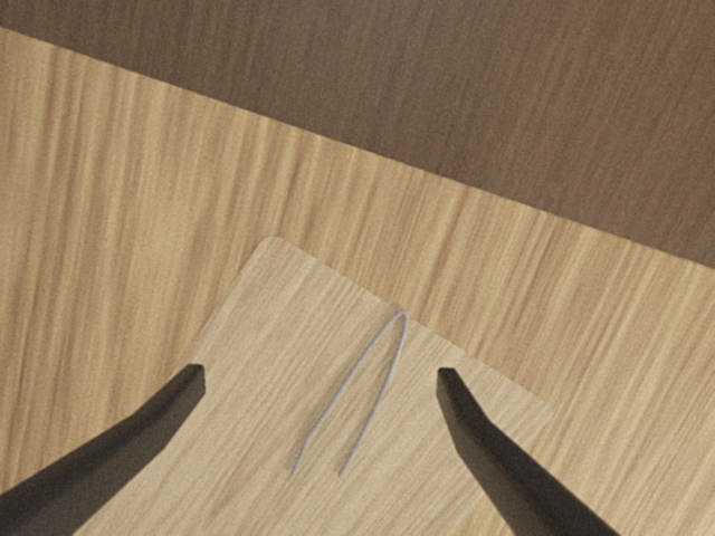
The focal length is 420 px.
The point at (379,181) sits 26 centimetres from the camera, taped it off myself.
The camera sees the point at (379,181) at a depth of 26 centimetres.
